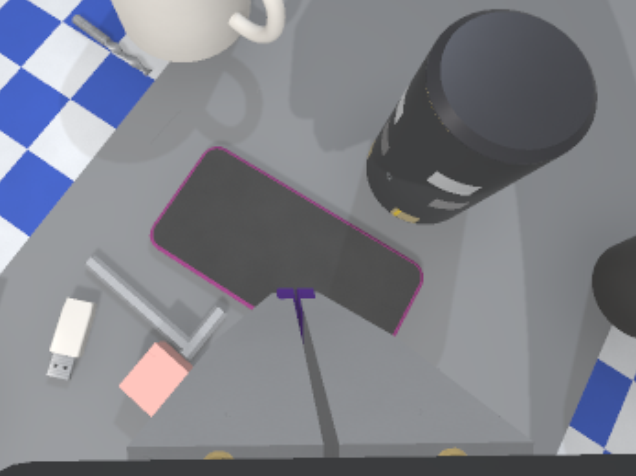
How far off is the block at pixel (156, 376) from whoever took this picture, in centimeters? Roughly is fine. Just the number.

25

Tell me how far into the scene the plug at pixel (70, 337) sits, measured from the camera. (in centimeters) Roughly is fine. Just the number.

26

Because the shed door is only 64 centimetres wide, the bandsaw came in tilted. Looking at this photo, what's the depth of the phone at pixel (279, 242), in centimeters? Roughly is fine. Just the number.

28

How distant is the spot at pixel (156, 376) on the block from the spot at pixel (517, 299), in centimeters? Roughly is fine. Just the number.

20

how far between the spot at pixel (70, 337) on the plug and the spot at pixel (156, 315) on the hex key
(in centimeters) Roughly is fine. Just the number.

5

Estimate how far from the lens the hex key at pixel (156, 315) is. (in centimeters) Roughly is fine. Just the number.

27

